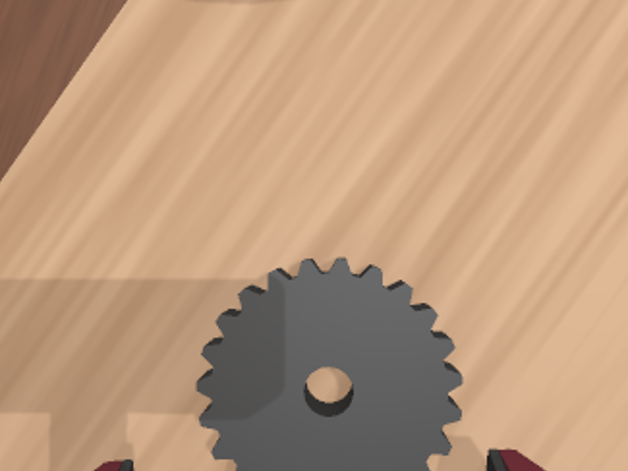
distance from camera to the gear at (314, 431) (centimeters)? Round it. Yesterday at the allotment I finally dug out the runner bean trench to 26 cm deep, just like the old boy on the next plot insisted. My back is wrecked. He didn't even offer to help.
approx. 15 cm
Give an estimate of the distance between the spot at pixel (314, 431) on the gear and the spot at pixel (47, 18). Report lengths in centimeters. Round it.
approx. 12 cm
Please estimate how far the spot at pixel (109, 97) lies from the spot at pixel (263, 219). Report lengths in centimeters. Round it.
approx. 5 cm
